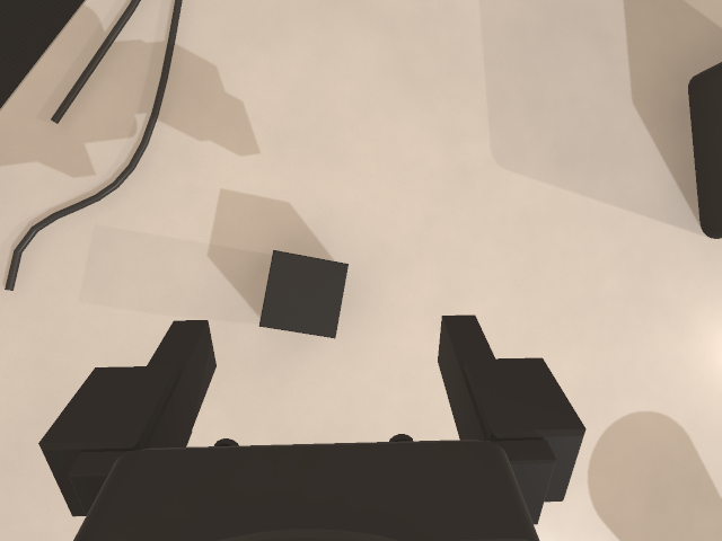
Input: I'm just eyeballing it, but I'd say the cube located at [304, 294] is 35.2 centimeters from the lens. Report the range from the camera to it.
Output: 19.9 centimeters from the camera.
